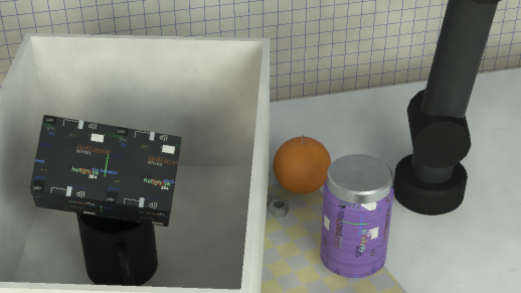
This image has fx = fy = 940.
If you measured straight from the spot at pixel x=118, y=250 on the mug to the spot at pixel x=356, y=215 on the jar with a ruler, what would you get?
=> The straight-line distance between the spot at pixel x=118, y=250 on the mug and the spot at pixel x=356, y=215 on the jar is 23.1 cm.
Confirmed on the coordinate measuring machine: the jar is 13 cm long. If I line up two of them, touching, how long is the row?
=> That comes to 26 cm.
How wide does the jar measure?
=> For the jar, the width is 6.8 cm.
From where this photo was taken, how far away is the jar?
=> In camera coordinates, the jar has a depth of 93.2 cm.
